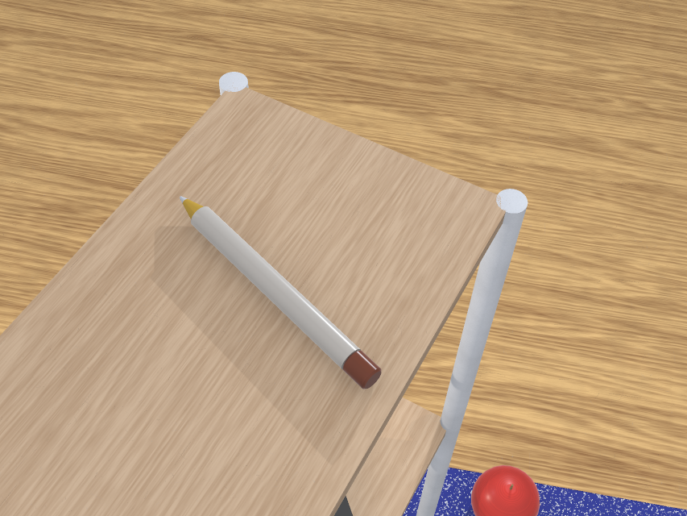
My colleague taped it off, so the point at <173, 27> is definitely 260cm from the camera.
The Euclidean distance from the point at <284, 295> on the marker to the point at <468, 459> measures 148.6cm.
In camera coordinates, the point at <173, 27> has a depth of 260cm.
